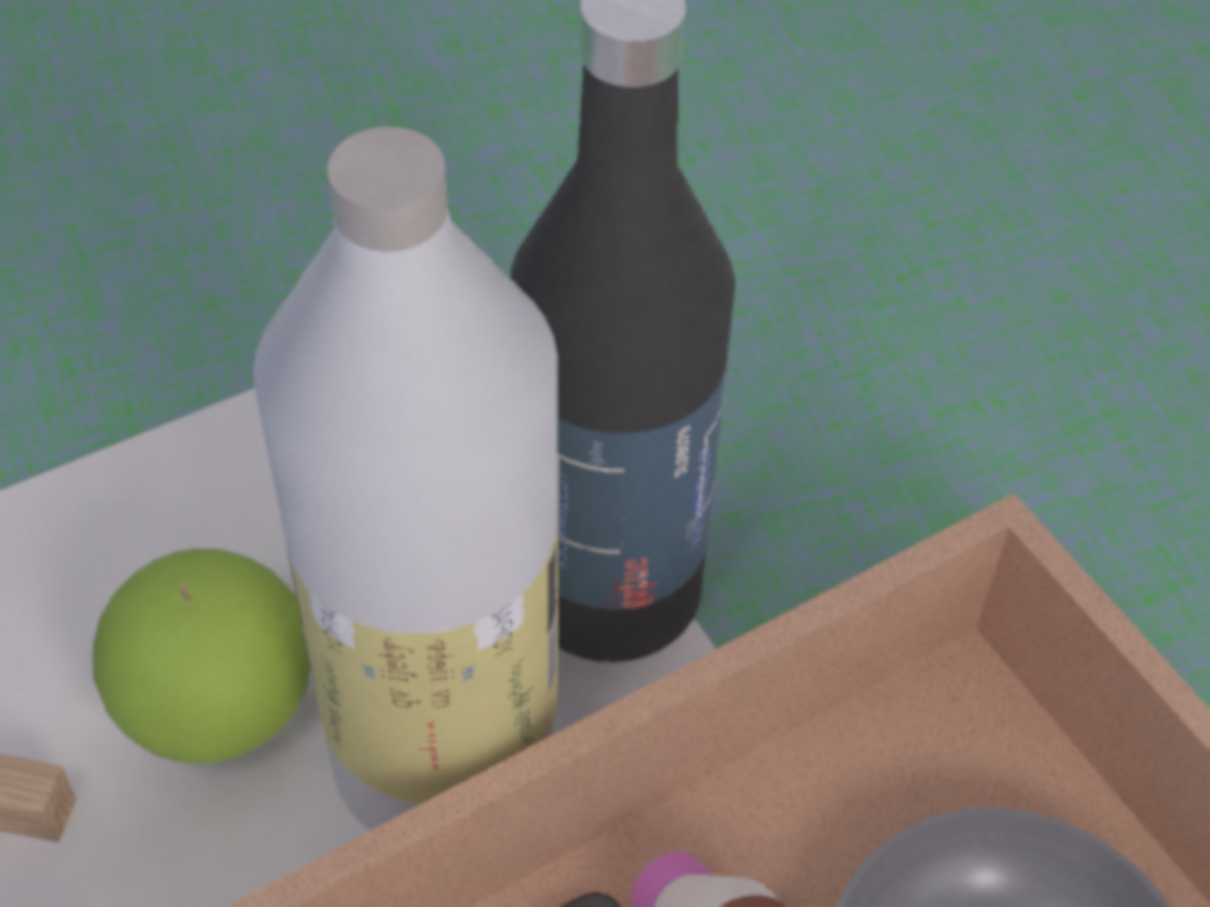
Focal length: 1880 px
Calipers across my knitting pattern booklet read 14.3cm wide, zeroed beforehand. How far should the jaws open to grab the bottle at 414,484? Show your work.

Distance ≈ 55.6 cm
Endpoints: (276, 497), (556, 442)
Apparent size = √((556 − 276)² + (497 − 442)²) = 285 px
True size = distance × apparent size ÷ focal length = 55.6 × 285 ÷ 1880 = 8.4 cm
